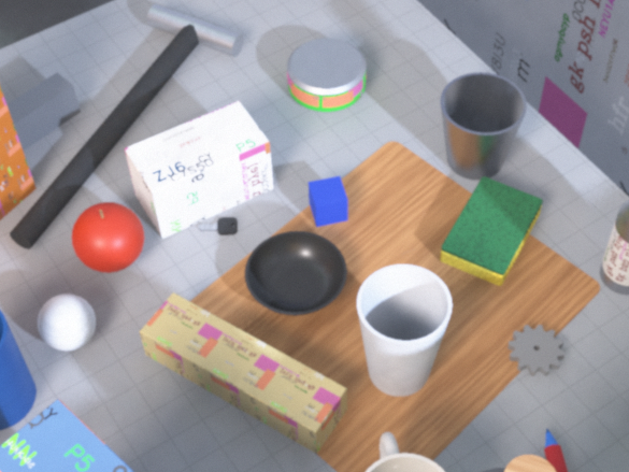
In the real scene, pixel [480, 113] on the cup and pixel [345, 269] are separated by 236 mm, point to point.
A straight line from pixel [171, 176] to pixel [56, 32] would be 328 mm long.
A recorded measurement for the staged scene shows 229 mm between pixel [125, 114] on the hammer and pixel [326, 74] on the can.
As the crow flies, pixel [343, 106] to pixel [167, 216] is 254 mm.
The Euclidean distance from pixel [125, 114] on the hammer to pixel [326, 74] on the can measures 229 mm.
